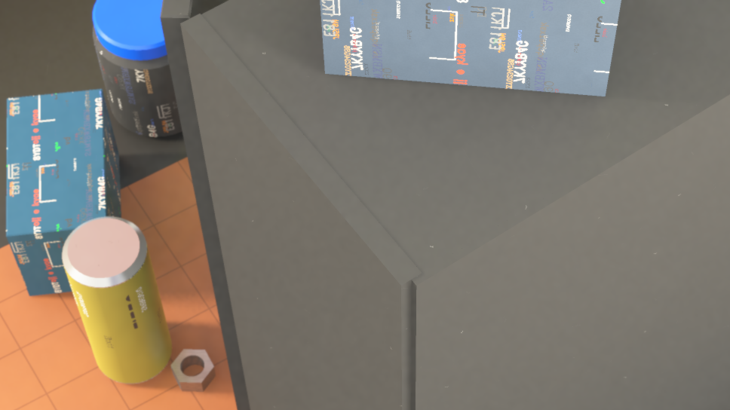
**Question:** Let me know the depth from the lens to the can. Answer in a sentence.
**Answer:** Its depth is about 100 centimeters.

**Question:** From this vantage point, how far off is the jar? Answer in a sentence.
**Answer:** I'd estimate 113.7 centimeters.

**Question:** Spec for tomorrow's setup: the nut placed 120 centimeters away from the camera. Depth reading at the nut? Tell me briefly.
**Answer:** Roughly 109.8 centimeters.

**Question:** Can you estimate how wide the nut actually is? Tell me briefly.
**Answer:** Close to 2.9 centimeters.

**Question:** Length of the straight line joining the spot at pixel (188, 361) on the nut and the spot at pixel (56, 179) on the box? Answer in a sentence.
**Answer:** I'd say 15.4 centimeters.

